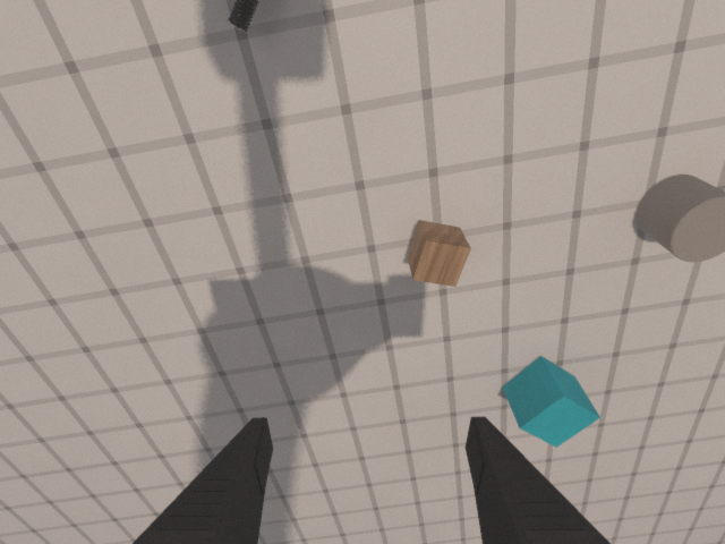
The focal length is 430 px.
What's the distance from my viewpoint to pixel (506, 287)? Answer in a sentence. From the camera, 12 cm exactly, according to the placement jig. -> That's 12 cm.
